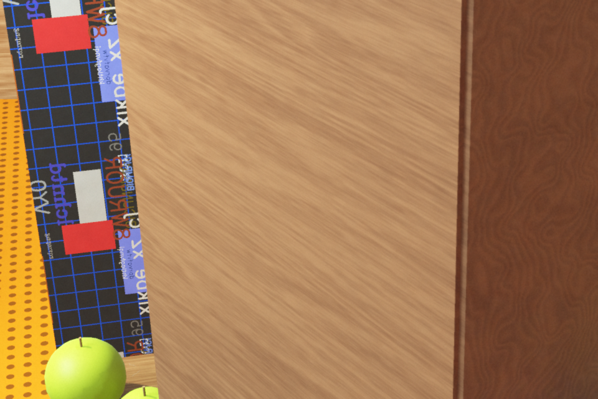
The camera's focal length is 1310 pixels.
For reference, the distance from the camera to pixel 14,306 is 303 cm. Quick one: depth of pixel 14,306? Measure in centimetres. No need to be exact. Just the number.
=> 303
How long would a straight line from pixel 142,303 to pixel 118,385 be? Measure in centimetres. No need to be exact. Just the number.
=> 41
